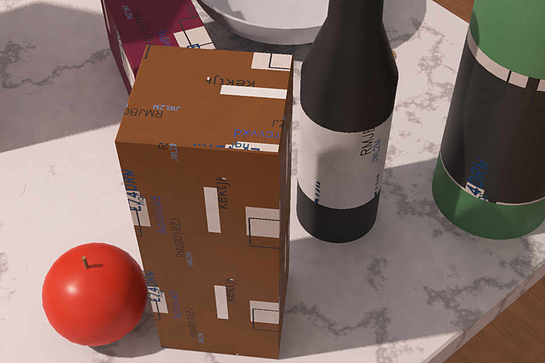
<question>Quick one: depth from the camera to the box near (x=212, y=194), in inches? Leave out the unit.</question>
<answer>15.3</answer>
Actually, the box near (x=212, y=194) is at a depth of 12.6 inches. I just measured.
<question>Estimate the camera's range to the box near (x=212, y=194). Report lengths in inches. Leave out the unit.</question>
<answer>12.6</answer>
